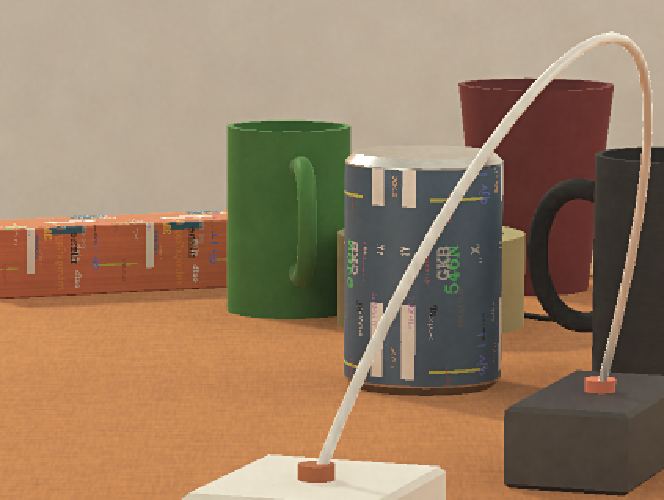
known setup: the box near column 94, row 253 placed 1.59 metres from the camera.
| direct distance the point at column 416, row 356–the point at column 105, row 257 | 0.3 metres. |
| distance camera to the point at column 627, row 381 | 1.2 metres. |
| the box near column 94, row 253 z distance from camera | 1.59 metres. |
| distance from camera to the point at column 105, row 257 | 1.59 metres. |
